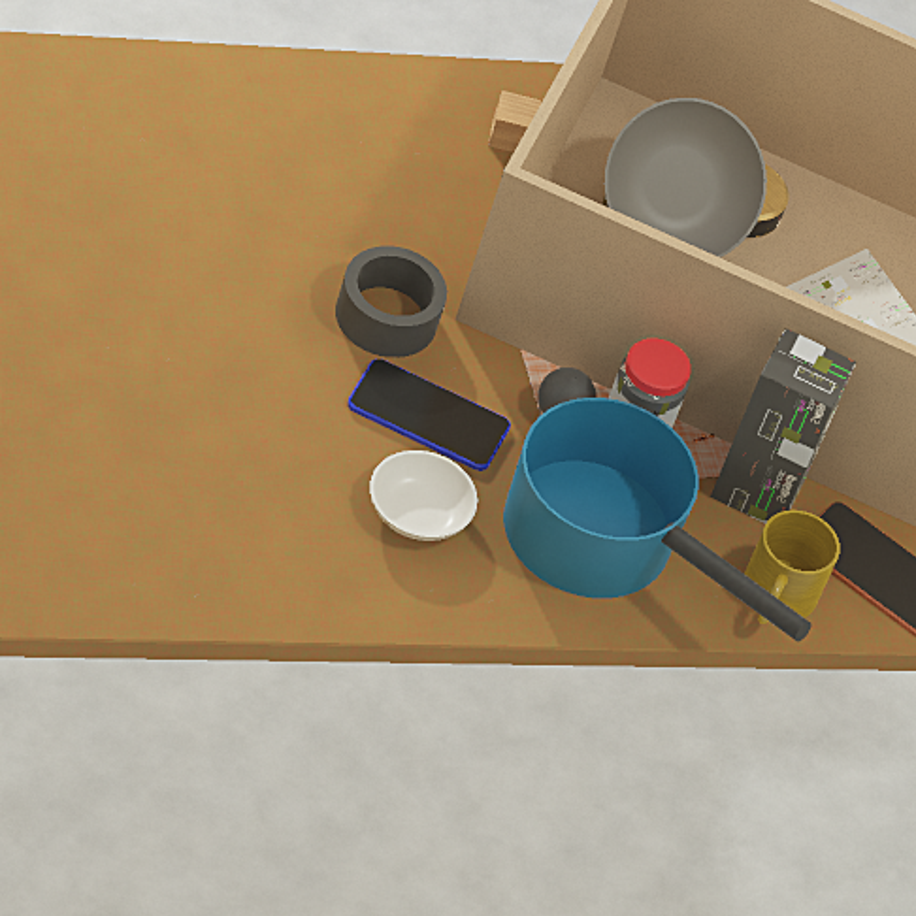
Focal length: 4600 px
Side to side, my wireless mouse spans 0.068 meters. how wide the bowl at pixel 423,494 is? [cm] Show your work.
Depth ≈ 434.9 cm
Opposite edges: (372, 495), (475, 495)
Span in the image = 475 - 372 = 103 px
Actual span = depth · span in the image / focal length = 434.9 · 103 / 4600 = 9.7 cm
